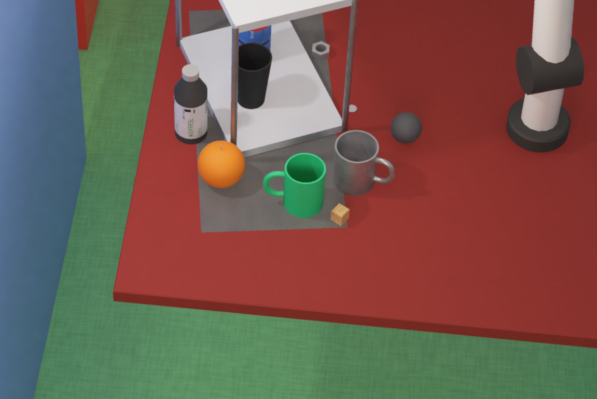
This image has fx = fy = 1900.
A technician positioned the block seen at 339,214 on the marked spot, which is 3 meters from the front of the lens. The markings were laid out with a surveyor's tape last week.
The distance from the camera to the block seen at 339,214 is 3 meters.
